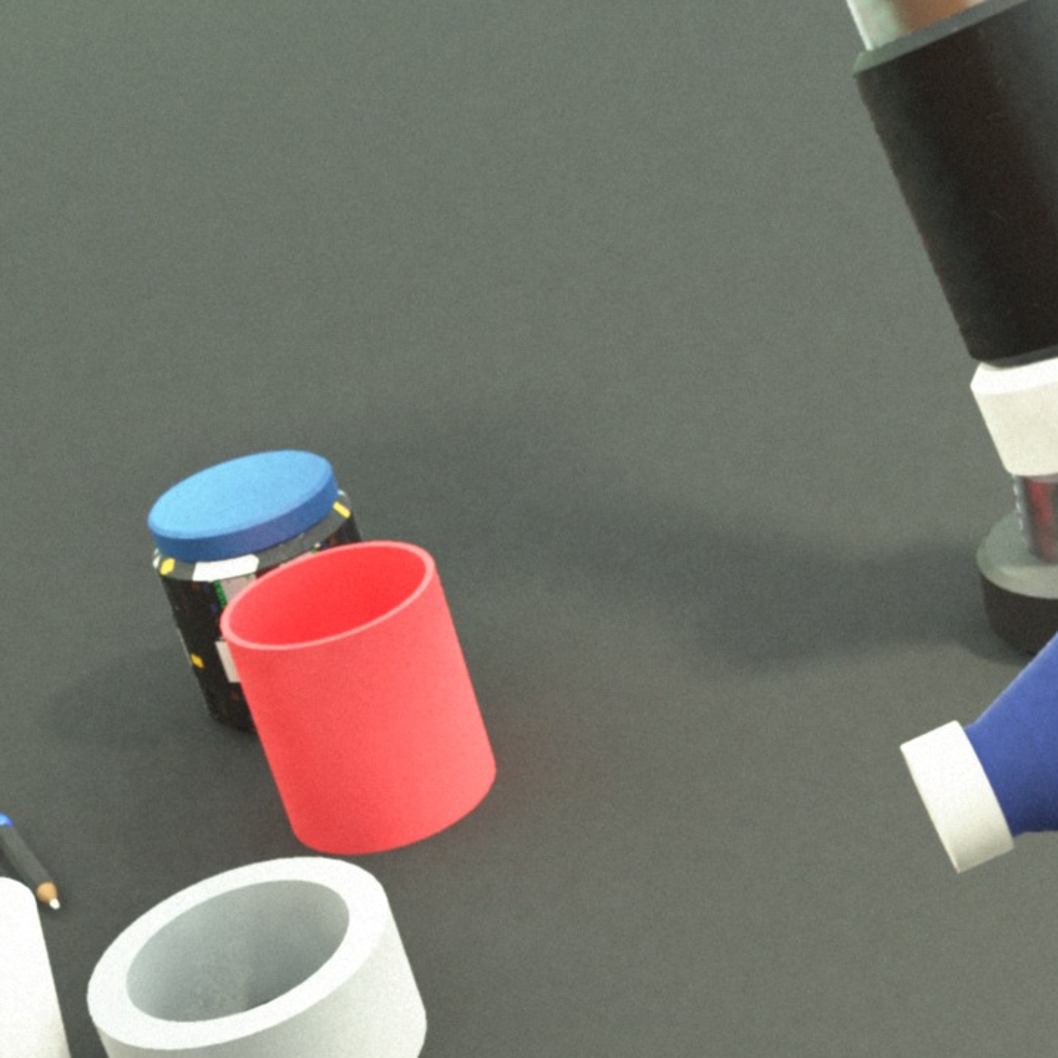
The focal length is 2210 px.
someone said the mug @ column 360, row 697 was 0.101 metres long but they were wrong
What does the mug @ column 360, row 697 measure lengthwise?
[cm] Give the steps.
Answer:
Distance from the camera ≈ 87.5 cm
Endpoints: (314, 555), (409, 841)
Apparent size = √((409 − 314)² + (841 − 555)²) = 301 px
True size = distance from the camera × apparent size / focal length = 87.5 × 301 / 2210 = 11.9 cm
